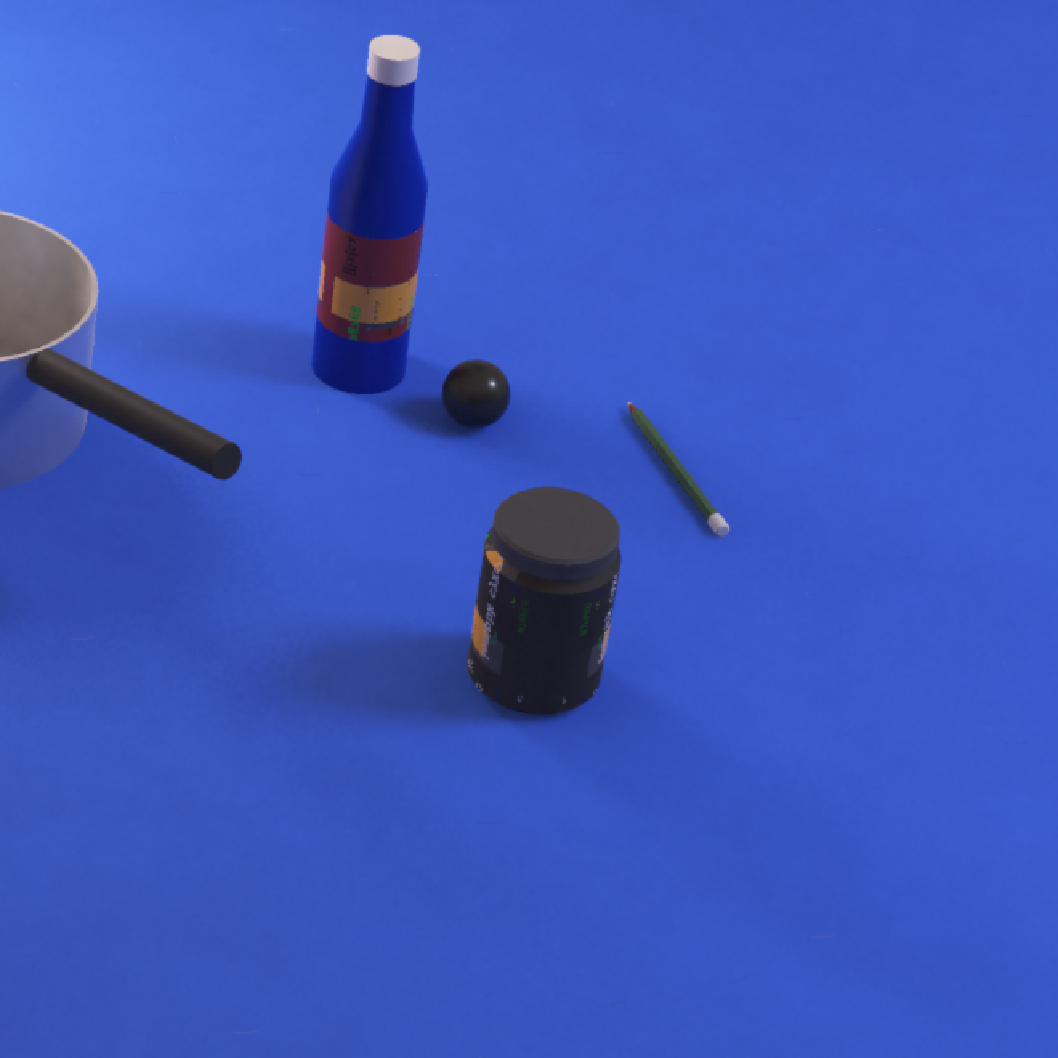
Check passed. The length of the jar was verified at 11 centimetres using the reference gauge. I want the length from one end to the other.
11 centimetres.
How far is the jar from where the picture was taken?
176 centimetres.
